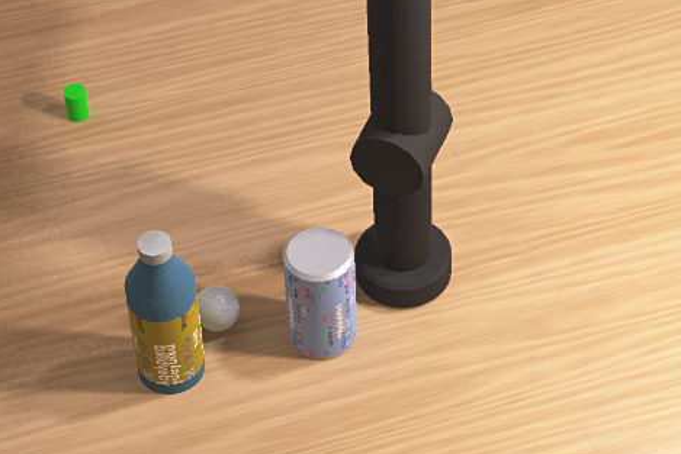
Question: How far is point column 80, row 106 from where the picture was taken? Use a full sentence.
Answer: The depth of point column 80, row 106 is 2.27 meters.

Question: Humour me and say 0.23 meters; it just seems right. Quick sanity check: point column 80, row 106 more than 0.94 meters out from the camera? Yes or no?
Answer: yes

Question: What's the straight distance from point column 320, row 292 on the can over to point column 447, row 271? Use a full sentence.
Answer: Taking depth into account, point column 320, row 292 on the can and point column 447, row 271 are 0.17 meters apart.

